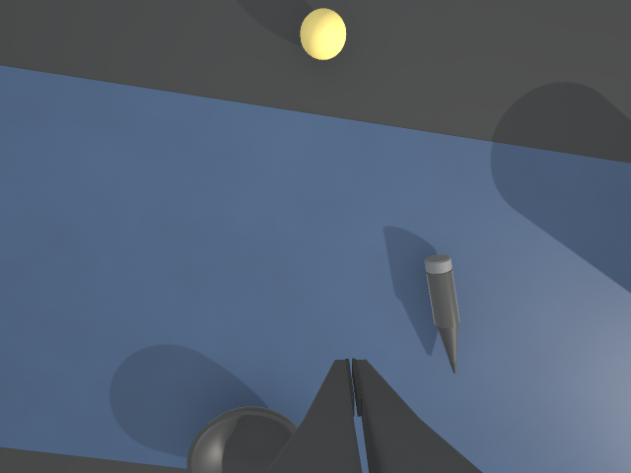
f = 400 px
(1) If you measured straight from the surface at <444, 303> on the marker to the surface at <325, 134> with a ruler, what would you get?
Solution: 133mm.
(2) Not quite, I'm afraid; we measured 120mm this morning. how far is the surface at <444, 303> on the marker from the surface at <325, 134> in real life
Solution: 120mm.
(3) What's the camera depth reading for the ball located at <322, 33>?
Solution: 198mm.
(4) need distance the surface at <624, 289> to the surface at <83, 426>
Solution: 361mm.
